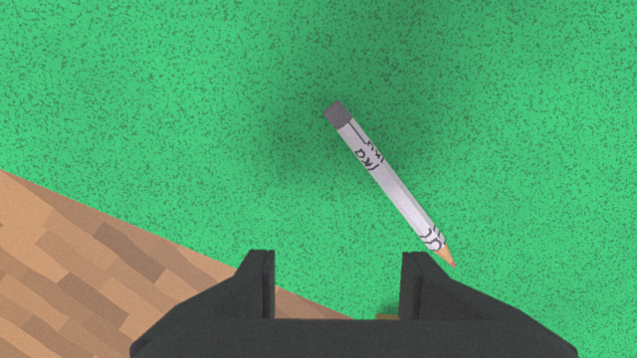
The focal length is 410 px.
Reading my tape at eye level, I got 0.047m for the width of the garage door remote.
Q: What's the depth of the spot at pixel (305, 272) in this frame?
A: roughly 0.236m
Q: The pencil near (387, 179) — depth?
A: roughly 0.212m
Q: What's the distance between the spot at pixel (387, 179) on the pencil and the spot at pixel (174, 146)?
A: roughly 0.112m
